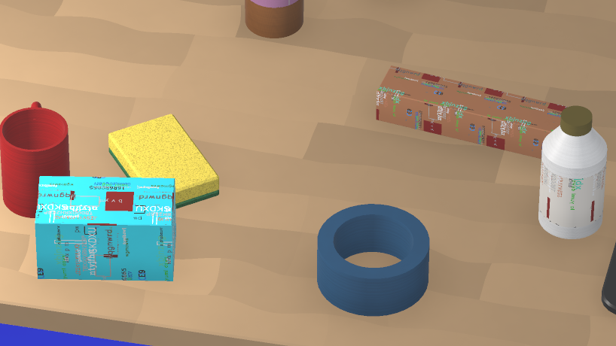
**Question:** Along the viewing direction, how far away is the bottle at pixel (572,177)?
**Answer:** The bottle at pixel (572,177) sits about 4.03 metres away.

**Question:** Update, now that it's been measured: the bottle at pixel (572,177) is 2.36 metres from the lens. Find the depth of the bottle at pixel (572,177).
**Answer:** It's 2.36 metres.

